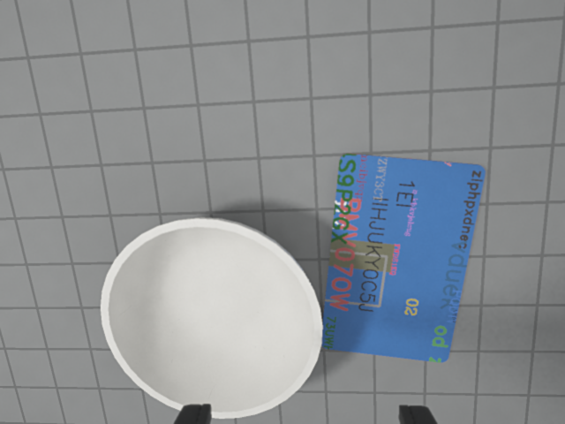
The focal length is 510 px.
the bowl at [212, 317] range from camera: 22 cm.
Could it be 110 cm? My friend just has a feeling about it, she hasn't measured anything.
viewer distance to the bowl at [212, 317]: 22 cm.
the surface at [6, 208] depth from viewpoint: 22 cm.
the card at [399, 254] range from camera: 20 cm.
